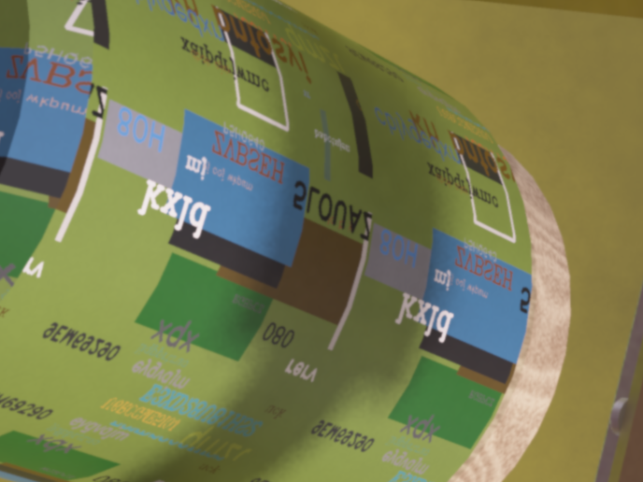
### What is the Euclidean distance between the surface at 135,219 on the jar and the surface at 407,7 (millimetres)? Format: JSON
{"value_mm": 1332}

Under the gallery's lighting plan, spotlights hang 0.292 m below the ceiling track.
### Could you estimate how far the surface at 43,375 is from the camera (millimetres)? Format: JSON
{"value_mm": 396}

